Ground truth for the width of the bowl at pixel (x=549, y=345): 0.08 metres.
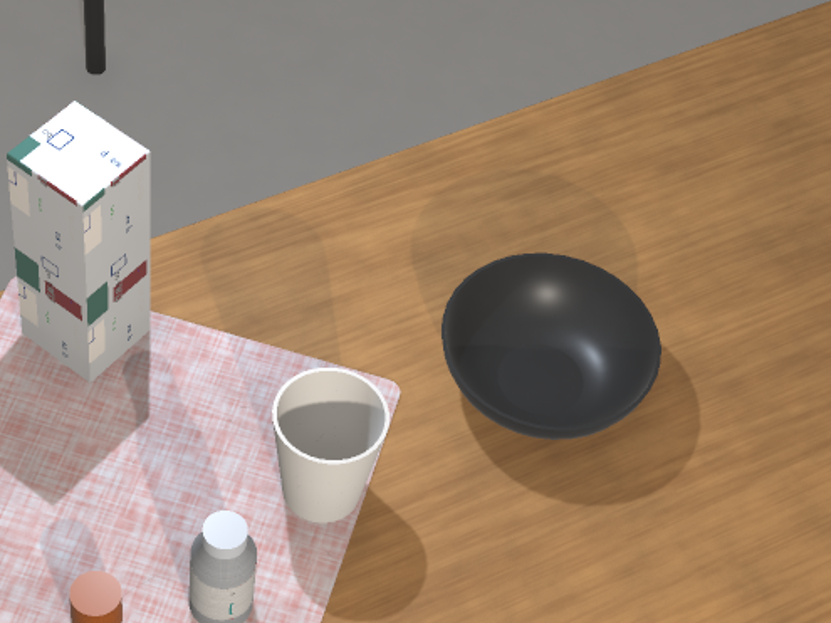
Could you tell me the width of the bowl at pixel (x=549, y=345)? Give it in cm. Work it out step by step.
Physical size ≈ 8.0 cm (your figure)
So the width is 8.0 cm.
